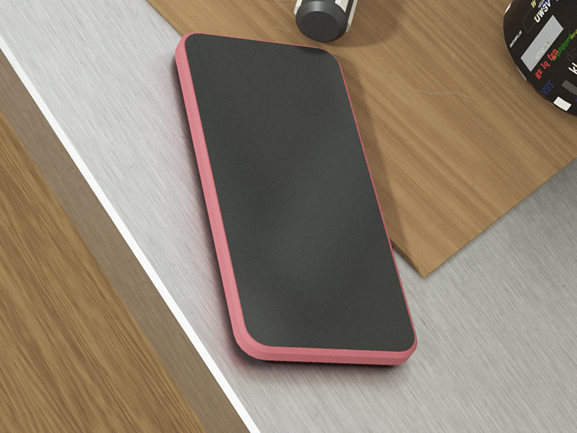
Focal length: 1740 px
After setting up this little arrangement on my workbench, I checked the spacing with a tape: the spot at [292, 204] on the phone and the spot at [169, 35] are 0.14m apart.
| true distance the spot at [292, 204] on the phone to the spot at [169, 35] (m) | 0.14 |
